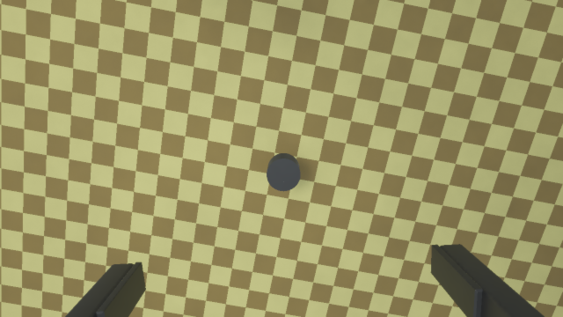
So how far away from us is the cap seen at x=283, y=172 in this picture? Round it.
11 inches

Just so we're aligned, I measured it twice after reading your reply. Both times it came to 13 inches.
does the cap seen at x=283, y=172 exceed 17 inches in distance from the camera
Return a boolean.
false

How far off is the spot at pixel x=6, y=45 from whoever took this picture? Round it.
13 inches

